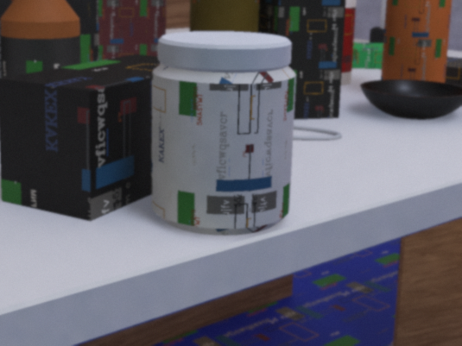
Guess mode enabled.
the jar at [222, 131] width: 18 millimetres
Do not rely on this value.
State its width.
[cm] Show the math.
Depth: about 47.2 cm
Endpoints: (152, 132), (293, 133)
Apparent size = sqrt((293 - 152)^2 + (133 - 132)^2) = 141 px
Focal length: about 830 px
True size = depth * apparent size / focal length = 47.2 * 141 / 830 = 8.0 cm
